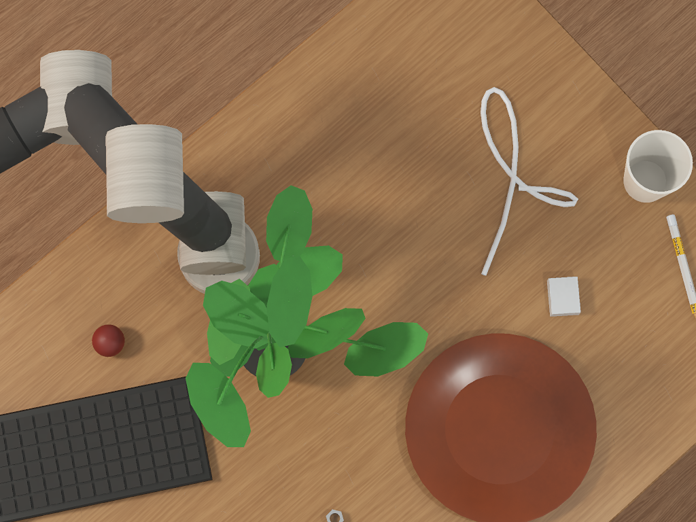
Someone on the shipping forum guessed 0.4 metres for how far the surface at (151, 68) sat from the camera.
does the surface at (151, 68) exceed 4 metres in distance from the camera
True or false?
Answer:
false
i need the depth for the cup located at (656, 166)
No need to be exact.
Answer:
2.2 metres
